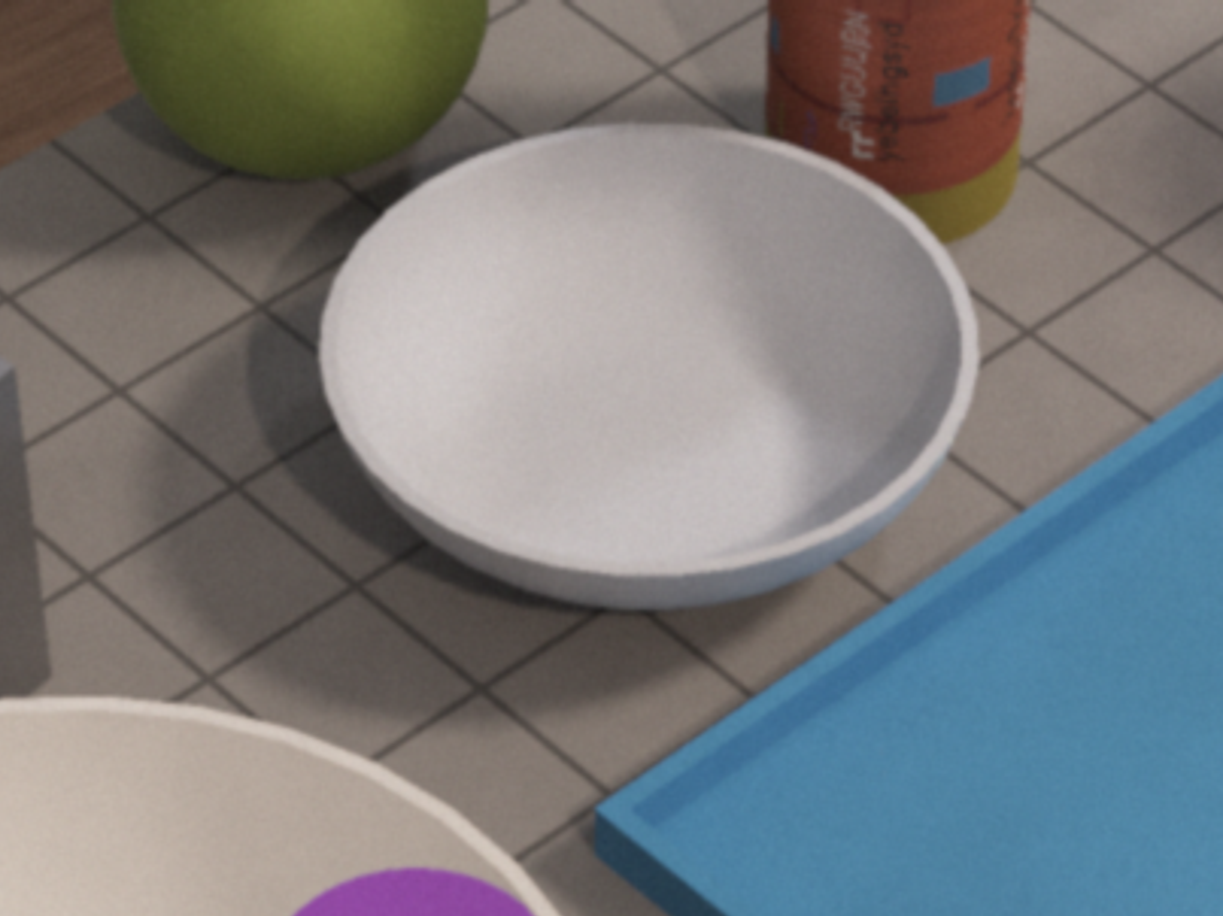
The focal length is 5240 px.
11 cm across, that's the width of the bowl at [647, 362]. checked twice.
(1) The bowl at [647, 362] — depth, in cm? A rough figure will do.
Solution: 92
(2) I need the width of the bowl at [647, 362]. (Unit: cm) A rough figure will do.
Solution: 11
